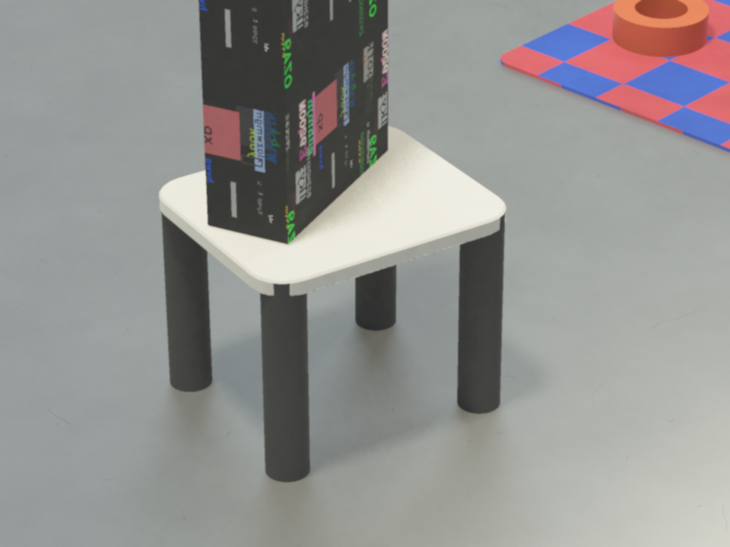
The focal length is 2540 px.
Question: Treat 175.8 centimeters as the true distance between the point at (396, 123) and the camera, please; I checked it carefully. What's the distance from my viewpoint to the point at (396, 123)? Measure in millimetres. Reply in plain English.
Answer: Relative to the camera, the point at (396, 123) sits at a depth of 1758mm.

